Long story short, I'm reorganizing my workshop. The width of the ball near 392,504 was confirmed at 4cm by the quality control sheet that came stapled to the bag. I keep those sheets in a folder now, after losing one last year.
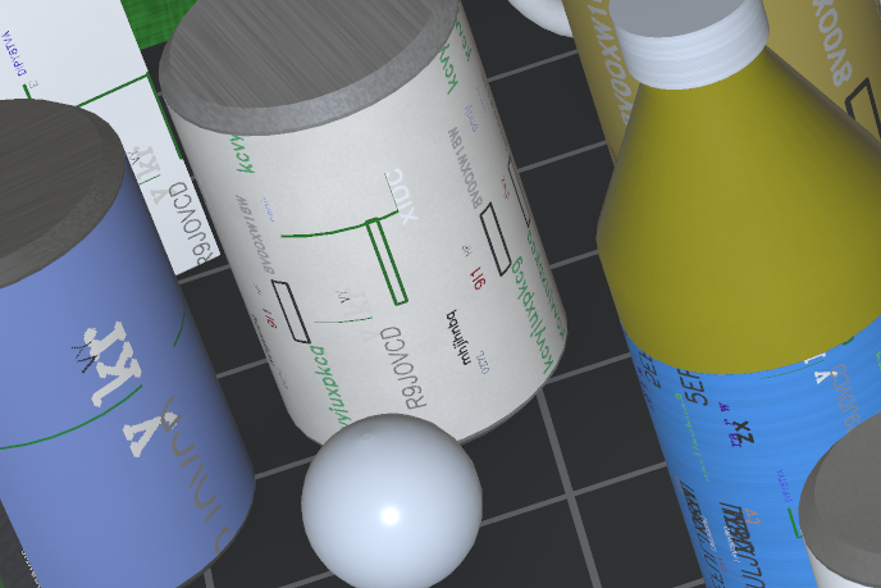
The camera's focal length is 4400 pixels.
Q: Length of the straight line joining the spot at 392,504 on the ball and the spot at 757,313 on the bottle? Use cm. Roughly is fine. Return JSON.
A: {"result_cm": 15}
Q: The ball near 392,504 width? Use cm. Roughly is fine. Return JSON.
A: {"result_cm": 4}
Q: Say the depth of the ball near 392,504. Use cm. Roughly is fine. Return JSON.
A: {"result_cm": 97}
